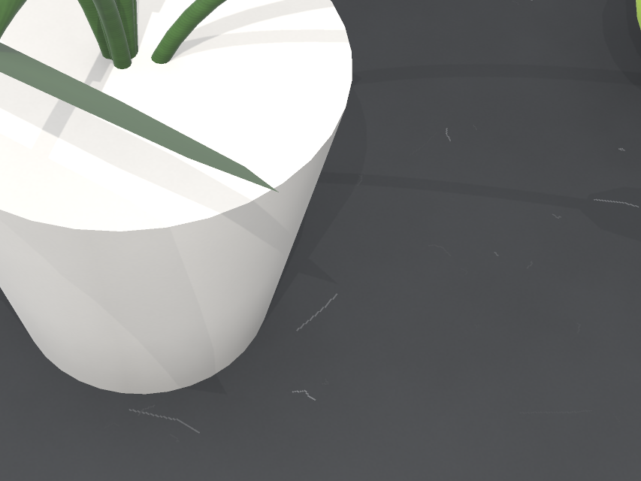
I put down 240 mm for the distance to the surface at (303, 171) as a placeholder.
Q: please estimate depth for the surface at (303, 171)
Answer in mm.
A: approximately 230 mm
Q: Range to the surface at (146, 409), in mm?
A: approximately 291 mm
